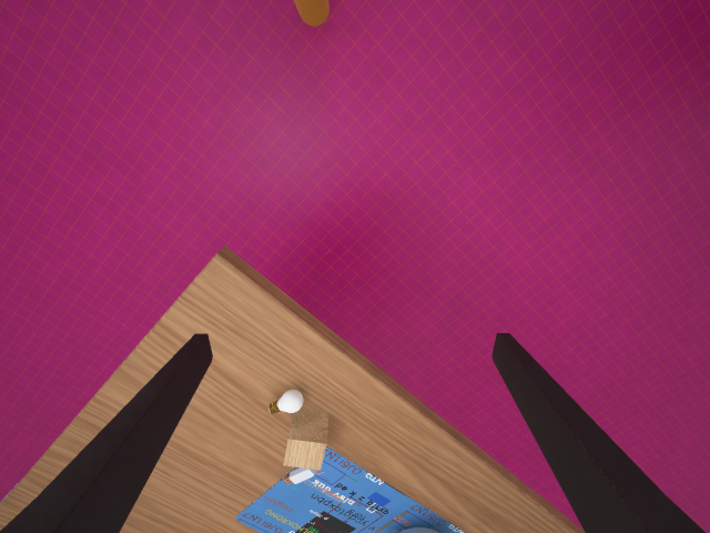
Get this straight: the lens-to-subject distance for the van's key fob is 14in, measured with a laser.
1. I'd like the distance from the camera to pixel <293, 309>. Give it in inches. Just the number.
15
